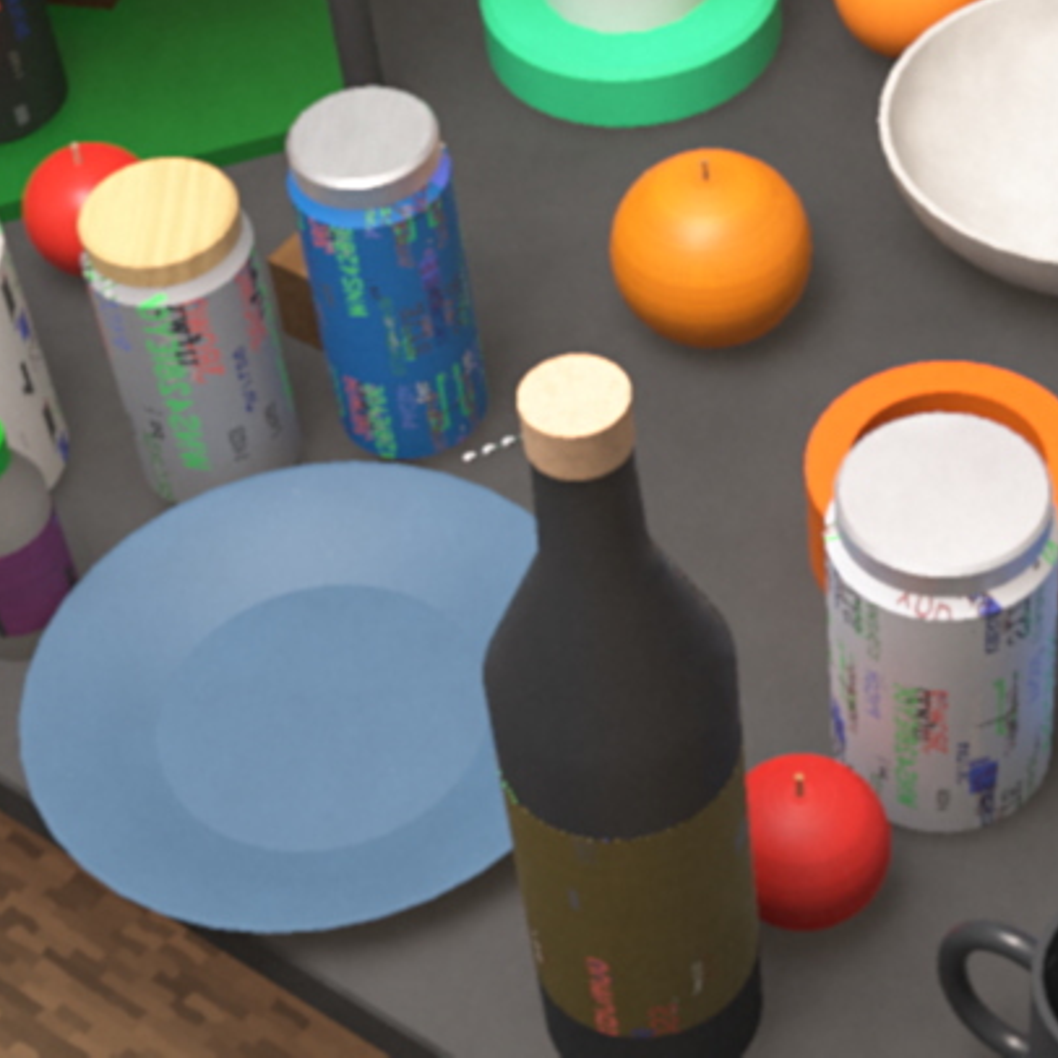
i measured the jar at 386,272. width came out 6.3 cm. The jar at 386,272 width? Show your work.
Actual size ≈ 6.3 cm (given)
So the width is 6.3 cm.
